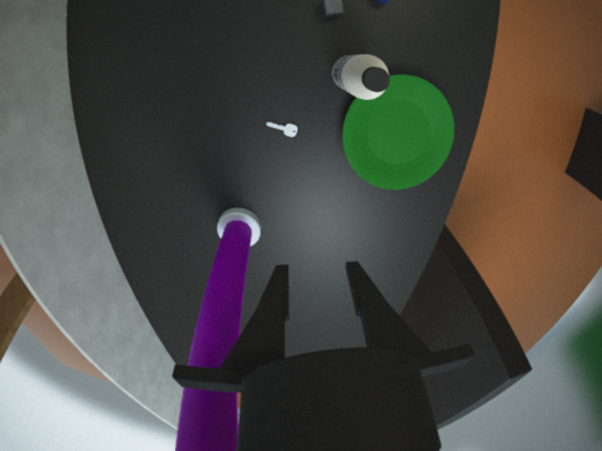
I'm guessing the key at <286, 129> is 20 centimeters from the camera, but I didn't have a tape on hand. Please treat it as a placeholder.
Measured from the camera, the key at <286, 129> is 43 centimeters away.
